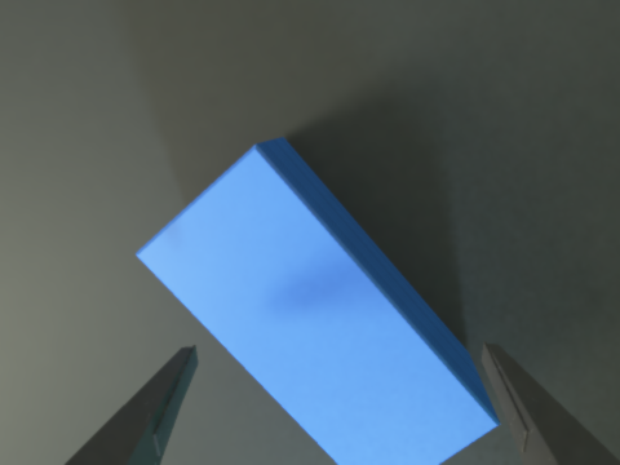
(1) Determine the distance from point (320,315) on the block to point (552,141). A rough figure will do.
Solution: 13 centimetres.
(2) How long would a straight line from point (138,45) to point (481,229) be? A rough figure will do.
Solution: 18 centimetres.
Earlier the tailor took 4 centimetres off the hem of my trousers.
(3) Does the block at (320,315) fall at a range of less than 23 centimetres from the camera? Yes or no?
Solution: Yes.
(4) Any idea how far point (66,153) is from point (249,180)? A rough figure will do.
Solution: 12 centimetres.
